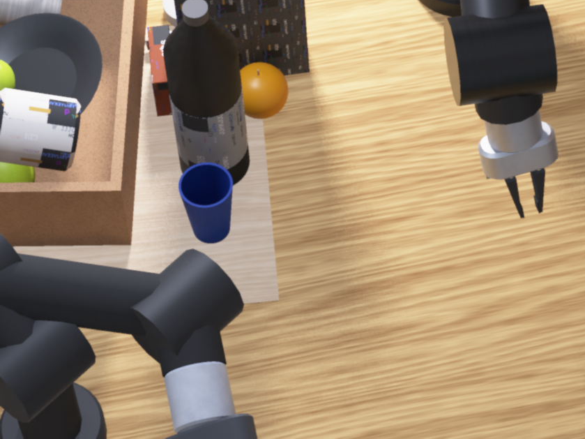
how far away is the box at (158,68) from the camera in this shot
2.93 metres

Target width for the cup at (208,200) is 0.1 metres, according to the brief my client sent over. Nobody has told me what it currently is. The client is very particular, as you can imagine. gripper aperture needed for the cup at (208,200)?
0.06 metres

